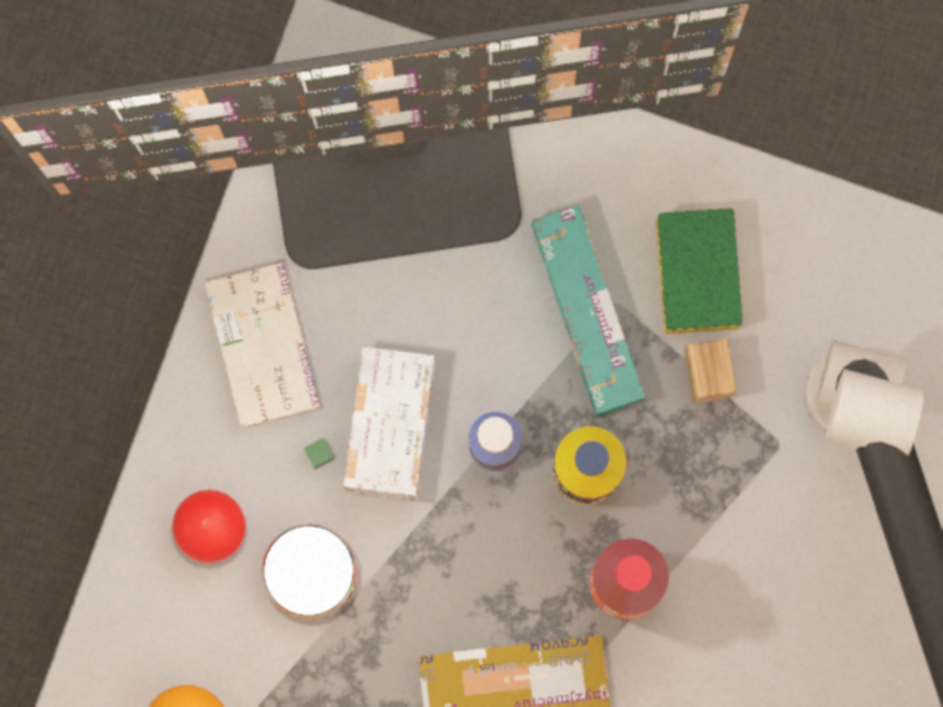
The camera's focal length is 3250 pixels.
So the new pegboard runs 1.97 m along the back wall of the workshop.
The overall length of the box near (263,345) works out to 0.14 m.
